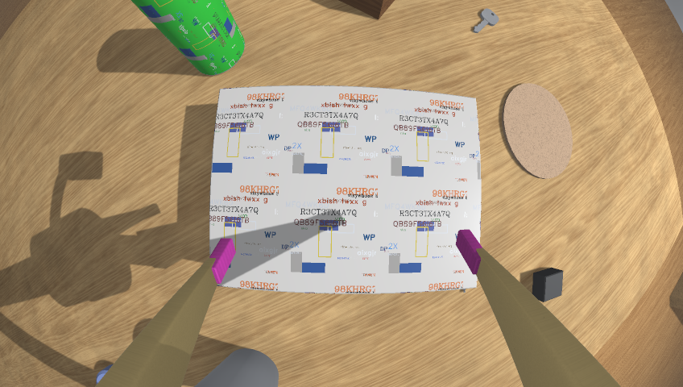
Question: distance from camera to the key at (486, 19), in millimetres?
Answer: About 232mm.

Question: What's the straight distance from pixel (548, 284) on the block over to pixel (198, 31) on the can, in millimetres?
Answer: About 359mm.

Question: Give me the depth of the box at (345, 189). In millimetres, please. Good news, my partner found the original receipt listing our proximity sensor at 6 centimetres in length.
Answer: About 170mm.

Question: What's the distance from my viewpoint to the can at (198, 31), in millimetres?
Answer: About 156mm.

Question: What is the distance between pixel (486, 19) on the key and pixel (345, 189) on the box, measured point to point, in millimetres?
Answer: About 247mm.

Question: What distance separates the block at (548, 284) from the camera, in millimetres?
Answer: About 205mm.

